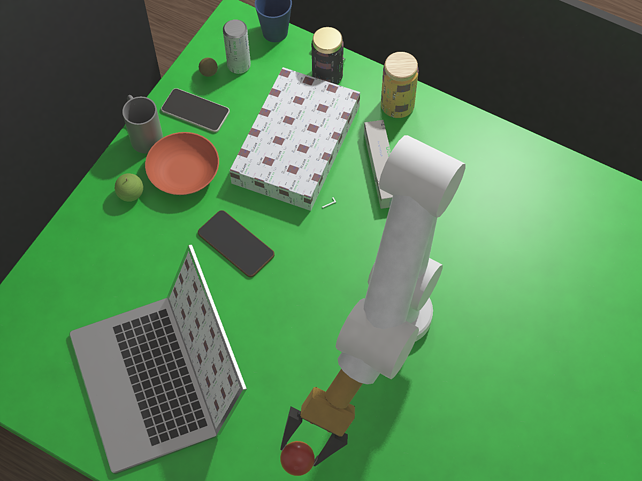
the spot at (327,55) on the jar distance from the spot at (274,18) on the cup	0.17m
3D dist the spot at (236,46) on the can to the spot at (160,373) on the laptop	0.74m
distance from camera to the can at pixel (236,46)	2.47m
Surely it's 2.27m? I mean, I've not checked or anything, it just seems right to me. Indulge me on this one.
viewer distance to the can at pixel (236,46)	2.47m
